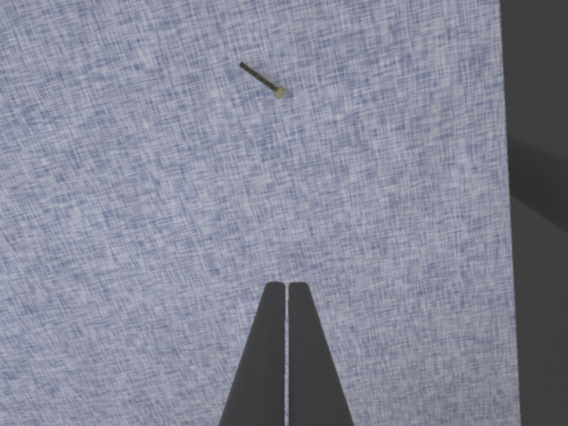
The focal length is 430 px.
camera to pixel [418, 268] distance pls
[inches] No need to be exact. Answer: Measured from the camera, pixel [418, 268] is 18in away.
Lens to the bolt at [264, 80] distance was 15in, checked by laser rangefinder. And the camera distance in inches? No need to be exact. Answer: Seen from the camera, the bolt at [264, 80] lies at a depth of 15in.
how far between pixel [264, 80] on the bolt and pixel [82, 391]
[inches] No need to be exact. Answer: The distance from pixel [264, 80] on the bolt to pixel [82, 391] is 17in.
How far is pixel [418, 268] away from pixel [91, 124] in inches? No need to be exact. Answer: The distance from pixel [418, 268] to pixel [91, 124] is 14in.
